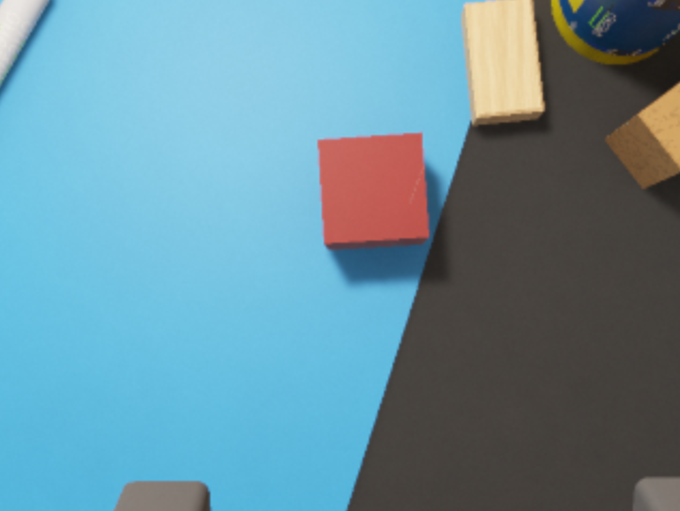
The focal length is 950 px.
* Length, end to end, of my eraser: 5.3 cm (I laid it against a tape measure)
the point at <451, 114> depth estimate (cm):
42.3
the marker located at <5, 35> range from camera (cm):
41.4
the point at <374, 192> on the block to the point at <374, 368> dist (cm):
8.3
